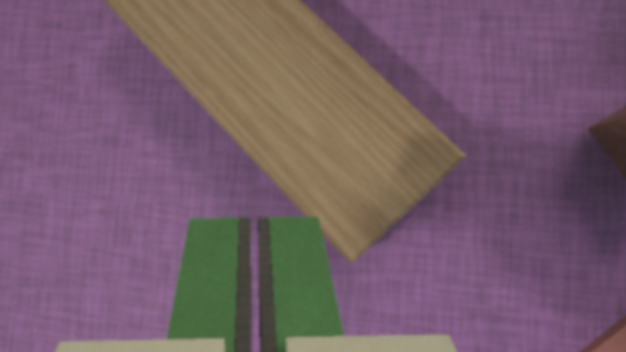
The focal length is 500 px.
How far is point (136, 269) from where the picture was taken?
about 18.6 centimetres

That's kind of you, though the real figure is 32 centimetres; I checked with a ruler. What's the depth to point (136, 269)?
32 centimetres

